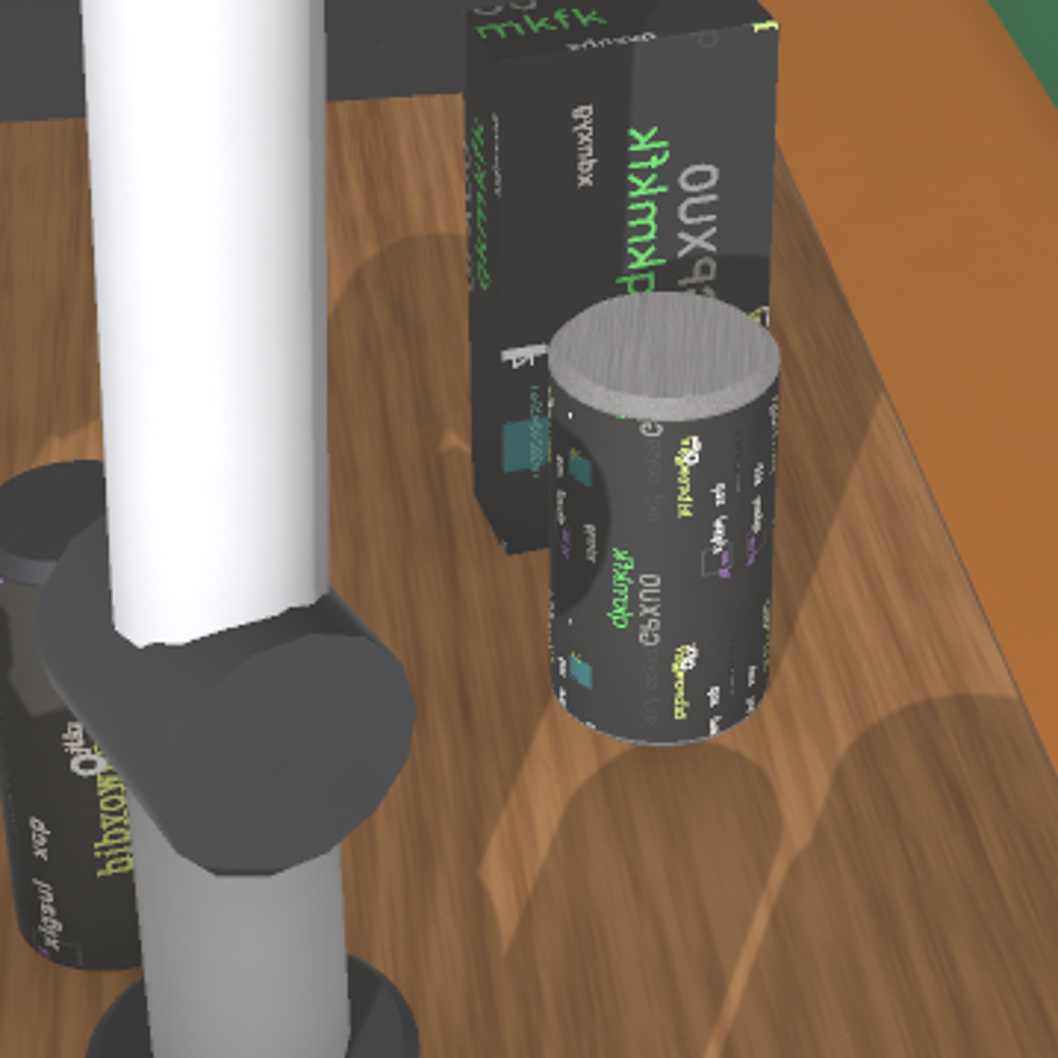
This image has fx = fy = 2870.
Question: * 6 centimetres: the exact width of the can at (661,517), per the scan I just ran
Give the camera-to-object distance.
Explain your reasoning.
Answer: Real size = 6.0 cm (from the question)
Opposite edges: (549, 518), (773, 518)
Apparent size = 773 − 549 = 224 px
Depth = focal length × real size ÷ apparent size = 2870 × 6.0 ÷ 224 = 76.9 cm
